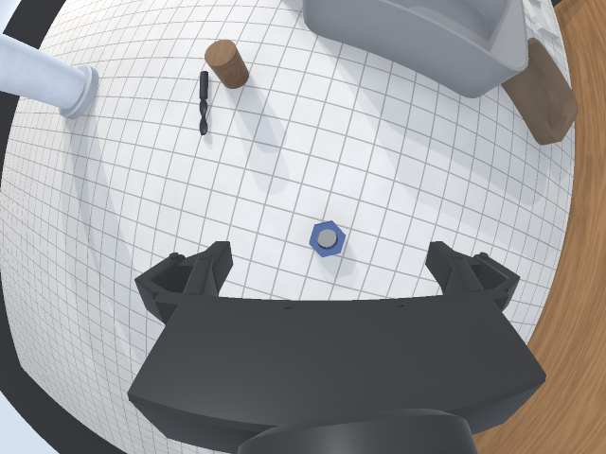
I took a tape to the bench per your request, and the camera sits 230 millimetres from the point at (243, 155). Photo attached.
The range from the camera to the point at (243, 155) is 230 millimetres.
